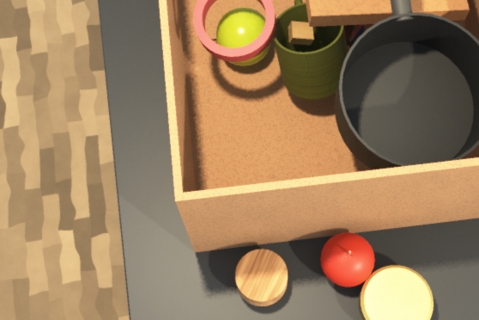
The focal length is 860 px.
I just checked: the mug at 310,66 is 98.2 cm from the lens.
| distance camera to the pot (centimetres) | 97 |
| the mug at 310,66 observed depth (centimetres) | 98.2 |
